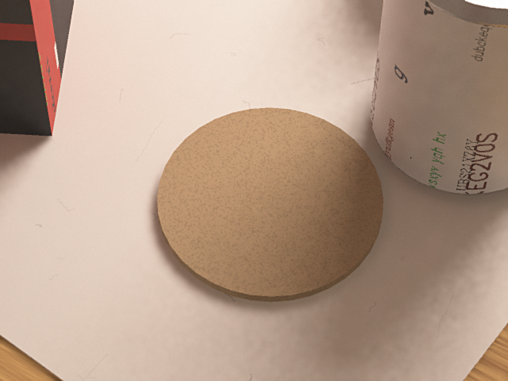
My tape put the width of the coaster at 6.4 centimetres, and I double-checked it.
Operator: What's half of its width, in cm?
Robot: 3.2 centimetres
